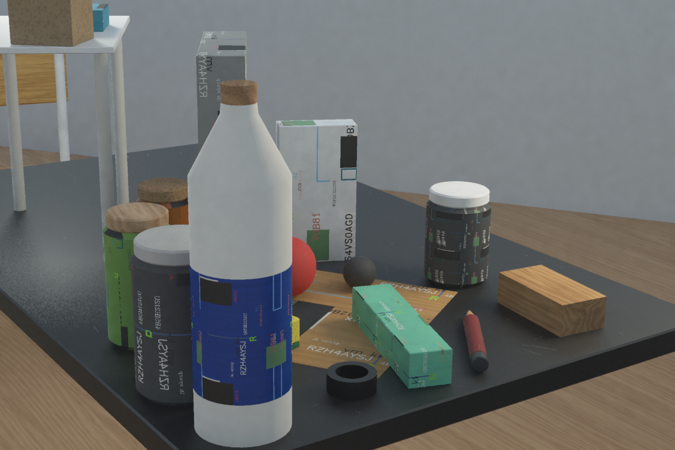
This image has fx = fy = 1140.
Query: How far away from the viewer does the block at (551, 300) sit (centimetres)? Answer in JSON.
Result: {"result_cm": 123.4}
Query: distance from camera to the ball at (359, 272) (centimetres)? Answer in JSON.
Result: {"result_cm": 133.8}
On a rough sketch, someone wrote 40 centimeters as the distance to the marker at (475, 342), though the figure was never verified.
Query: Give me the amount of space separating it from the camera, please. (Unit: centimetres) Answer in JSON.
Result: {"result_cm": 116.8}
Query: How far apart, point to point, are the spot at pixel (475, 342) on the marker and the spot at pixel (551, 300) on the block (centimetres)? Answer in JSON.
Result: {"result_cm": 11.9}
